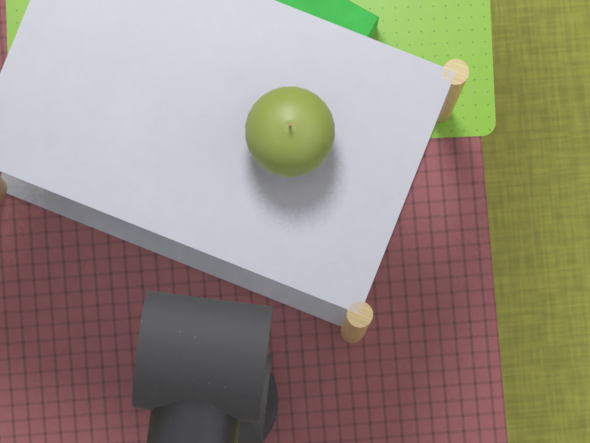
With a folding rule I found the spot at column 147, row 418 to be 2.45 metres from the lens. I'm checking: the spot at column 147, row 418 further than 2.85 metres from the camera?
No
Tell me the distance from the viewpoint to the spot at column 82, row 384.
2.45 metres
